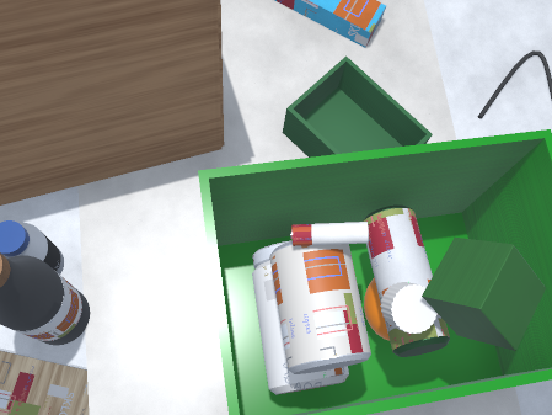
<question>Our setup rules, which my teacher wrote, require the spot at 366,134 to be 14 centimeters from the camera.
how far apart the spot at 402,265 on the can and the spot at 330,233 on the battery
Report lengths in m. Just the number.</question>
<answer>0.085</answer>
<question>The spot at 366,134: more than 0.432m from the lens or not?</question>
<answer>yes</answer>
